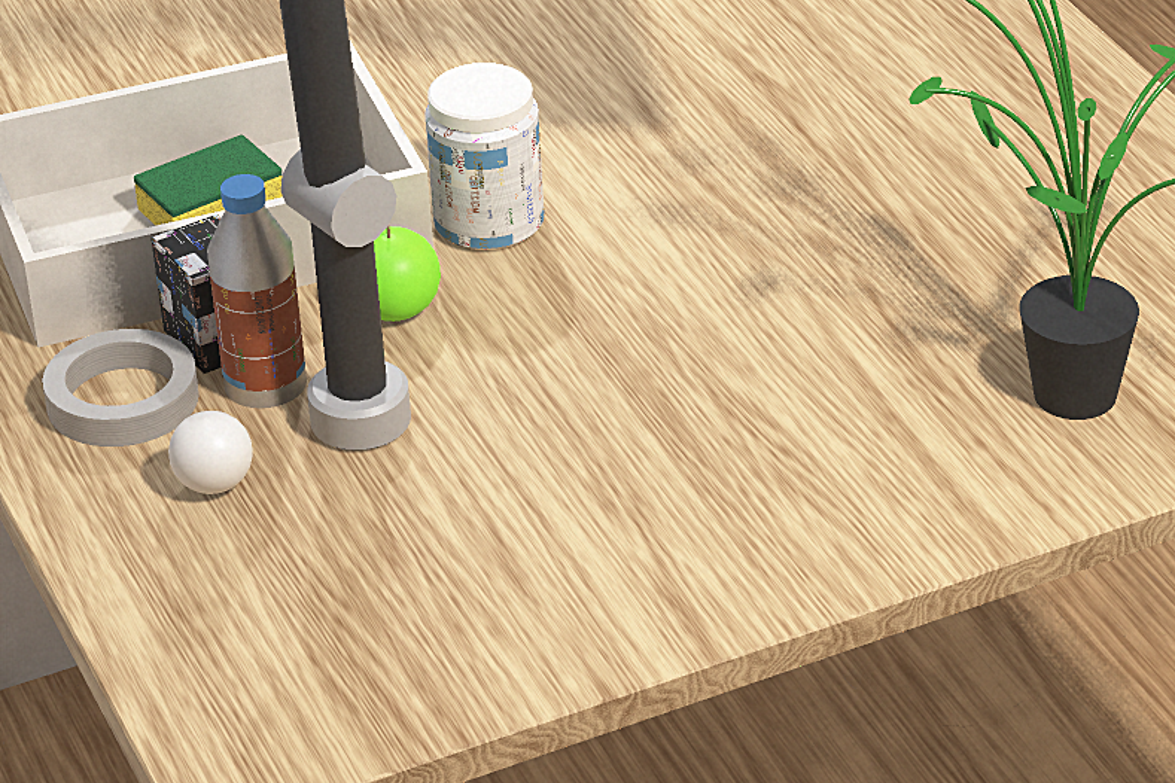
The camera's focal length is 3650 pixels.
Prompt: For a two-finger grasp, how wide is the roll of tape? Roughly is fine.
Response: 0.1 m.

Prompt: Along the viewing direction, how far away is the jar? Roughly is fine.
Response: 2.7 m.

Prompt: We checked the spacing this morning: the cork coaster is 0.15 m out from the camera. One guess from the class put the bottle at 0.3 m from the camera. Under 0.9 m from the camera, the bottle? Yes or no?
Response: No.

